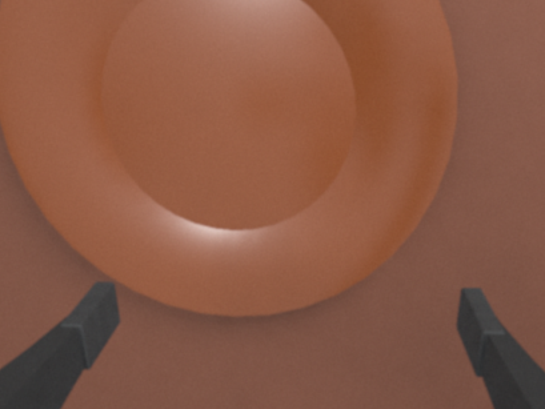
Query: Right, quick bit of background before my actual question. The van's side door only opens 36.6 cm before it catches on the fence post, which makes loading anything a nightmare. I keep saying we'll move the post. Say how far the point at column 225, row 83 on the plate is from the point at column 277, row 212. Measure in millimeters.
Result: 77 mm
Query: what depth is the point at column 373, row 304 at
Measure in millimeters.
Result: 322 mm
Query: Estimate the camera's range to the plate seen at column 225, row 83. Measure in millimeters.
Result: 284 mm
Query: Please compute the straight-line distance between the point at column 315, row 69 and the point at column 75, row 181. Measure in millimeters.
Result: 146 mm
